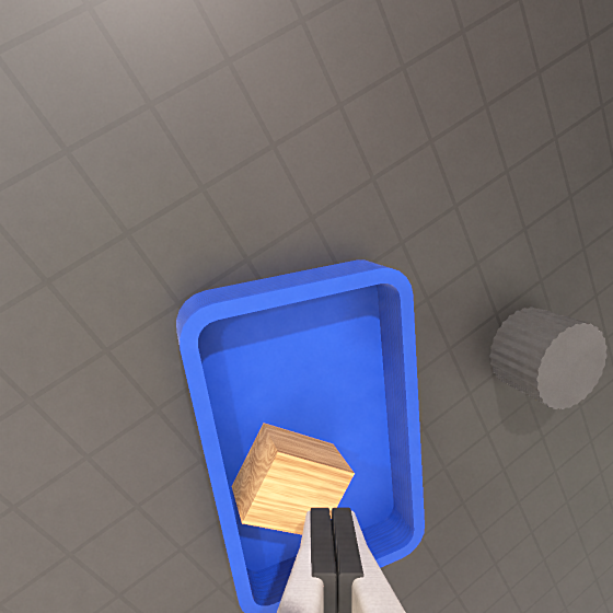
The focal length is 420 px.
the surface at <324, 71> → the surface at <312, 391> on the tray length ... 138mm
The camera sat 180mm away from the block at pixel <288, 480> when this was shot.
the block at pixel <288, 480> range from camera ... 180mm
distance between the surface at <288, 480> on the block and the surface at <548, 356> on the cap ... 139mm
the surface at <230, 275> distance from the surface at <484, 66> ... 150mm
